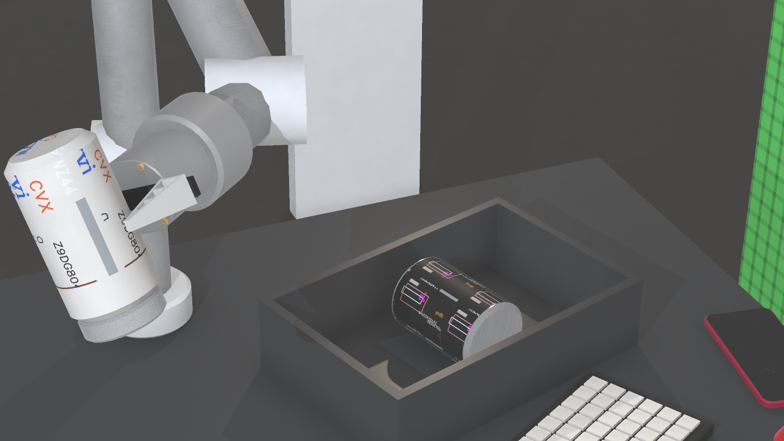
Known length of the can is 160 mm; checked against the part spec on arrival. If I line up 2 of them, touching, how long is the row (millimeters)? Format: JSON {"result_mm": 320}
